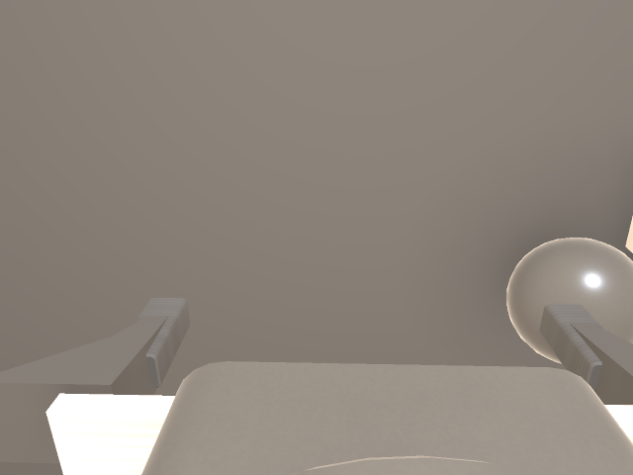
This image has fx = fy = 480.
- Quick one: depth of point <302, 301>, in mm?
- approx. 194 mm
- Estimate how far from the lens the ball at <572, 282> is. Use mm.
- approx. 145 mm
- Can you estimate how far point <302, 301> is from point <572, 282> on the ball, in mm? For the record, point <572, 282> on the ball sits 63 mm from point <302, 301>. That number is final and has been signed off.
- 63 mm
